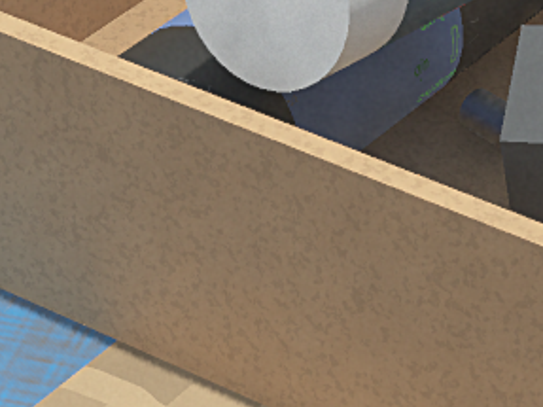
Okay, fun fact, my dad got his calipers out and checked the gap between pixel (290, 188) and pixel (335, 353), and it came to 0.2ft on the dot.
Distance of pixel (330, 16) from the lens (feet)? Along the camera's viewing axis, pixel (330, 16) is 3.7ft out.
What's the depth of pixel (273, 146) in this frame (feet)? Measured from the camera, pixel (273, 146) is 3.6ft away.
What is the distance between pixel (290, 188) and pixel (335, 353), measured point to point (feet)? The direct distance between pixel (290, 188) and pixel (335, 353) works out to 0.2ft.
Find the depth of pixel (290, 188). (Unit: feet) Pixel (290, 188) has a depth from the camera of 3.6ft.
